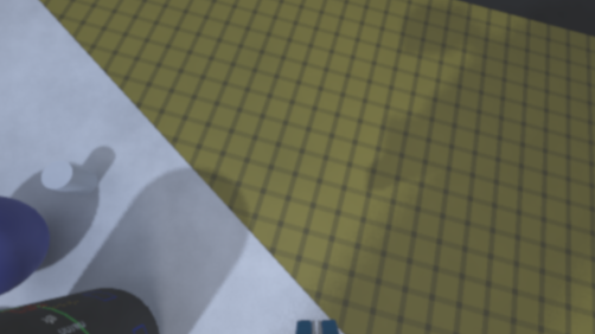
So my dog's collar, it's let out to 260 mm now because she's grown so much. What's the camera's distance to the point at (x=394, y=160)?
212 mm
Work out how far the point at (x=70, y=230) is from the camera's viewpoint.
192 mm
